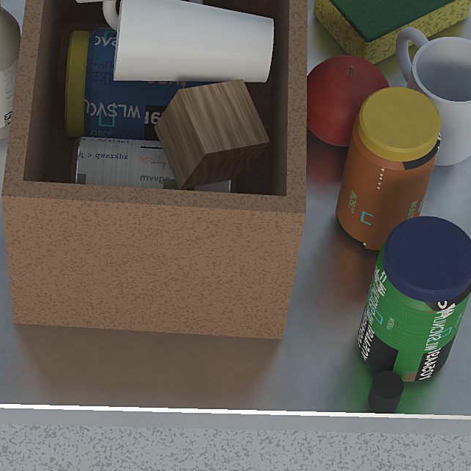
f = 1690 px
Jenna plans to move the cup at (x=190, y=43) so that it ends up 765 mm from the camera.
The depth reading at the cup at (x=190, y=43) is 1199 mm.
